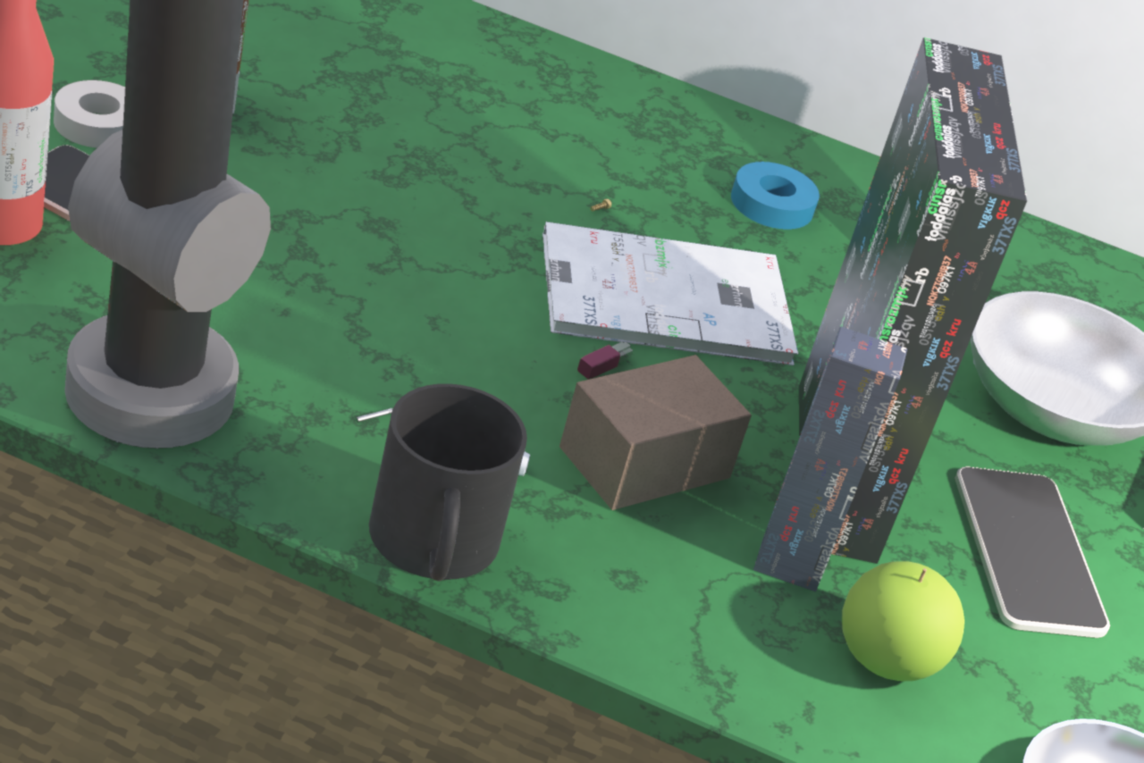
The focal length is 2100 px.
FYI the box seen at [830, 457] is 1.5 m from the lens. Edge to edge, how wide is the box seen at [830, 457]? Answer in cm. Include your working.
Depth ≈ 150.0 cm (your figure)
Edge pixels: (796, 447), (863, 471)
Size in pixels = √((863 − 796)² + (471 − 447)²) = 71 px
Physical size = depth × size in pixels / focal length = 150.0 × 71 / 2100 = 5.1 cm
